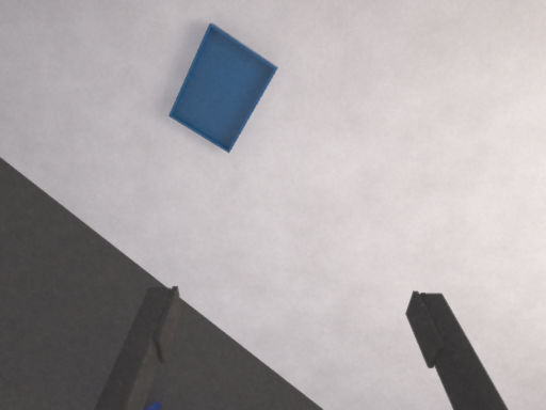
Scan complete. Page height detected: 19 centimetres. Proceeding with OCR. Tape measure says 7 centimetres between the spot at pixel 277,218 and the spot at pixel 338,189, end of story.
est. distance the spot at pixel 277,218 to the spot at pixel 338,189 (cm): 7
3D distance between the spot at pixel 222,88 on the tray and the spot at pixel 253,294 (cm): 24
